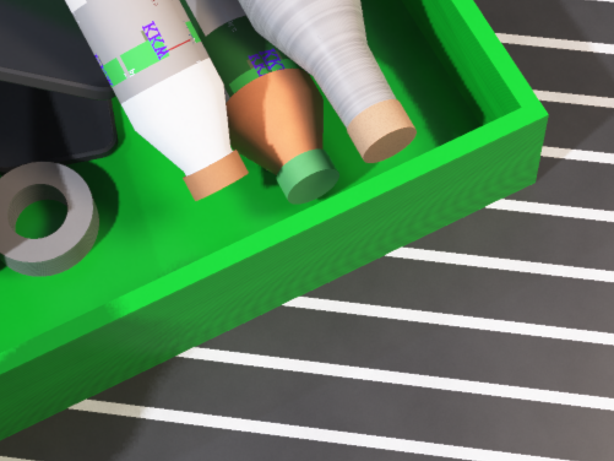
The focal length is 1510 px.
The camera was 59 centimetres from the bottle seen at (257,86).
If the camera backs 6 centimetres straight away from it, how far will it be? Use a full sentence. That comes to 65 centimetres.
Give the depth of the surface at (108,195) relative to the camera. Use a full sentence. The surface at (108,195) has a depth from the camera of 62 centimetres.
